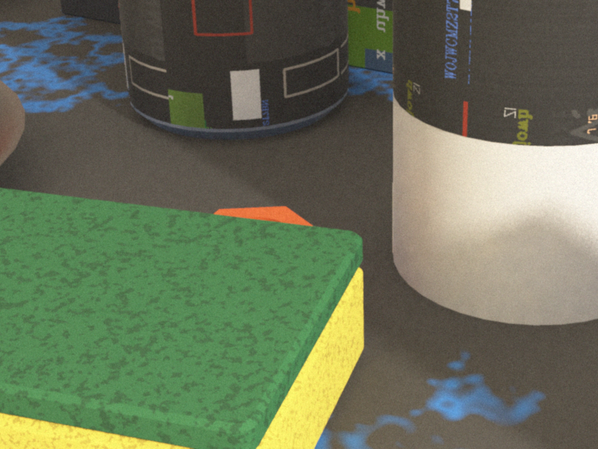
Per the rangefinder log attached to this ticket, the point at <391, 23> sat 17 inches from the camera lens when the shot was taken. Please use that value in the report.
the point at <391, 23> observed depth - 17 inches
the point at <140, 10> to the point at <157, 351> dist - 7 inches
